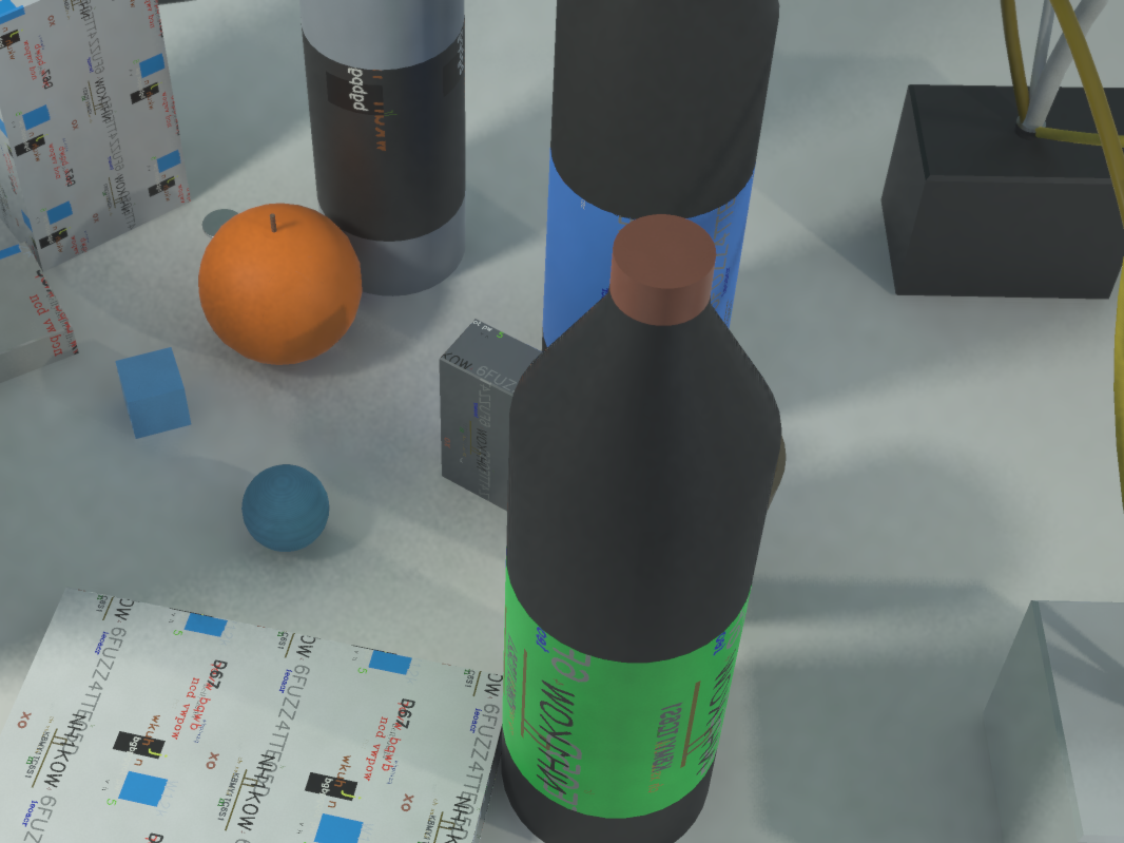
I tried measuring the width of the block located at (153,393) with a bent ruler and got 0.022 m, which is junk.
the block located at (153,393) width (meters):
0.028
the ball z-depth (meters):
0.819
